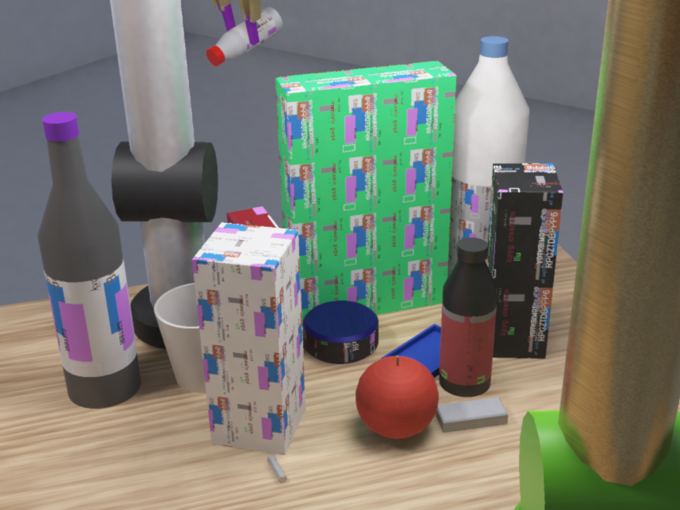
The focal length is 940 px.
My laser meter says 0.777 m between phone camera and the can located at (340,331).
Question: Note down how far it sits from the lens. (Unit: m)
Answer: 0.777

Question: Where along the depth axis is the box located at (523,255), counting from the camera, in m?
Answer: 0.737

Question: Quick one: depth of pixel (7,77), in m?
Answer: 3.24

